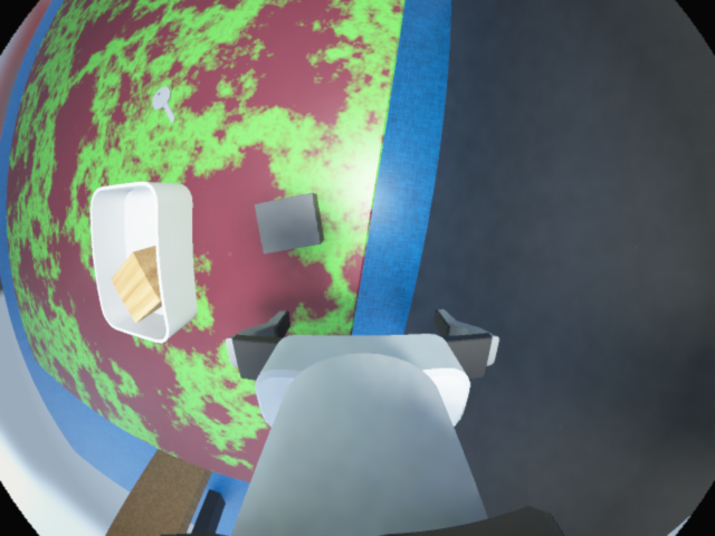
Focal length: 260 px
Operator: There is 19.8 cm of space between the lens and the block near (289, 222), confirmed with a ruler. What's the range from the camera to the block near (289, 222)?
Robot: 19.8 cm
